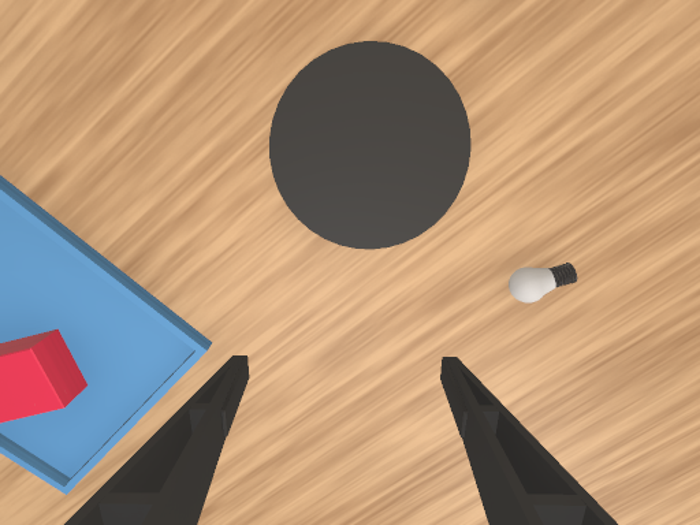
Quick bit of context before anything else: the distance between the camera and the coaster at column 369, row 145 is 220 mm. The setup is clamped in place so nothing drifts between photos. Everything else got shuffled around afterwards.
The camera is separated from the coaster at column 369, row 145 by 220 mm.
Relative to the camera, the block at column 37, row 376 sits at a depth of 238 mm.
